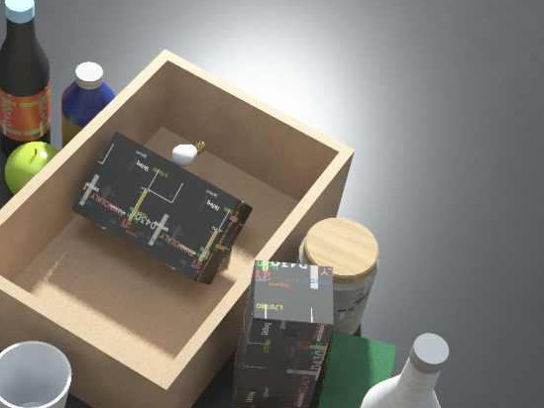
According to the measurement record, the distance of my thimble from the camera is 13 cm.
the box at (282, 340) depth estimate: 117 cm
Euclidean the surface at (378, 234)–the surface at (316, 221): 11 cm
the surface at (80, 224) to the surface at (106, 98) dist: 15 cm
